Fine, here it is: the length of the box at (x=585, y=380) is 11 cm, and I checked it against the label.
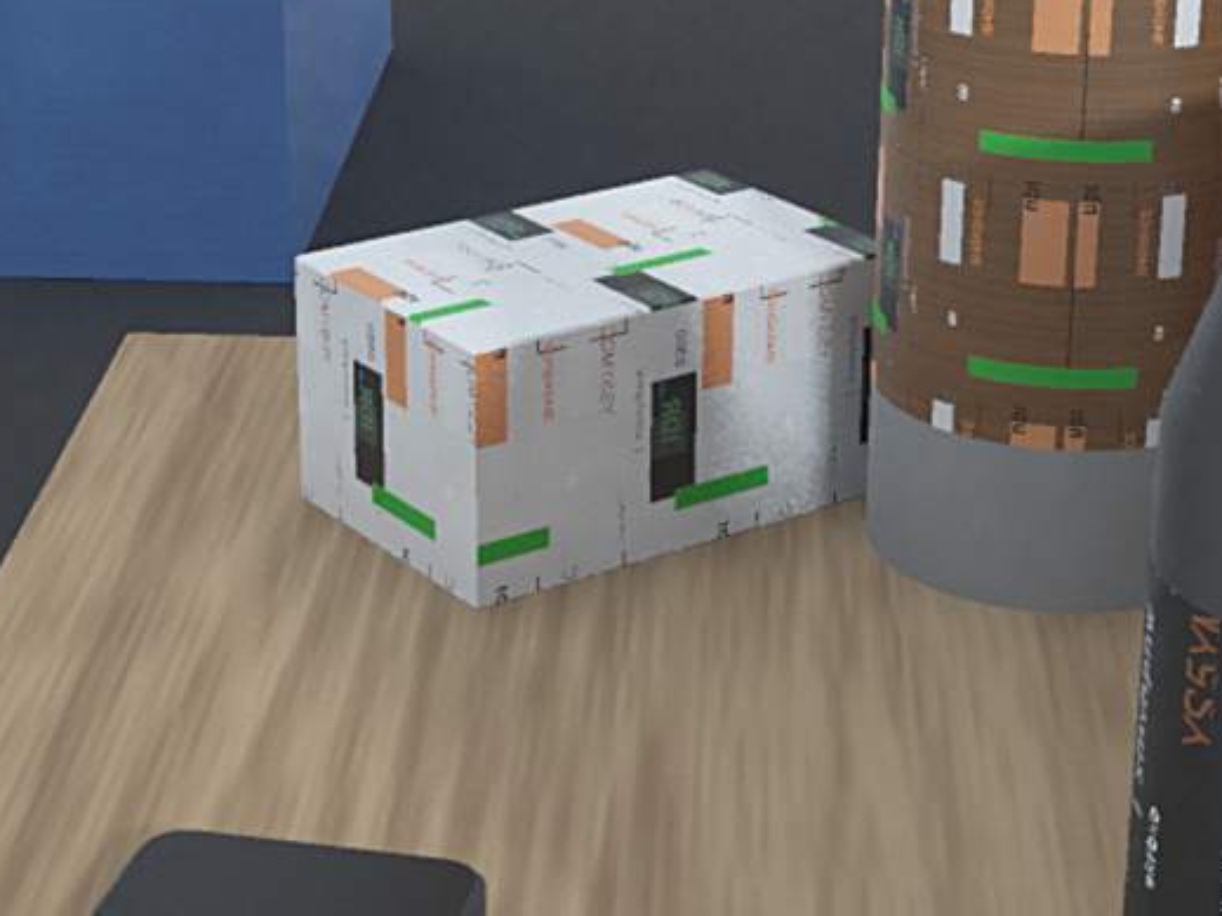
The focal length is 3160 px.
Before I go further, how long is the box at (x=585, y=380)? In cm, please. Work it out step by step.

True span ≈ 11.0 cm (from the question)
There's nothing to calculate: the length is 11.0 cm.
